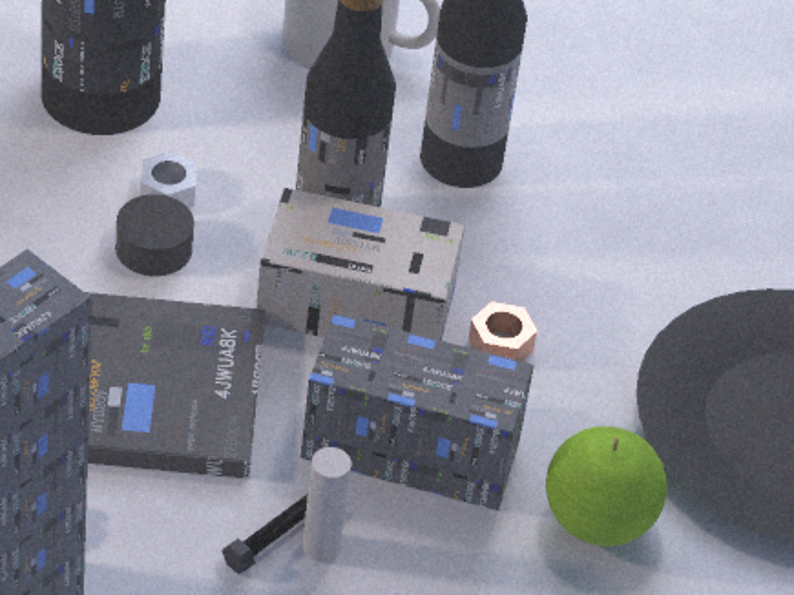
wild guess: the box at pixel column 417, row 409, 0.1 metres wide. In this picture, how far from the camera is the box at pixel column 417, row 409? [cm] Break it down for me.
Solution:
Actual span ≈ 13.5 cm
Edges: (310, 383), (520, 438)
Span in the image = √((520 − 310)² + (438 − 383)²) = 217 px
Focal length ≈ 2790 px
Distance = focal length × actual span ÷ span in the image = 2790 × 13.5 ÷ 217 = 173.6 cm
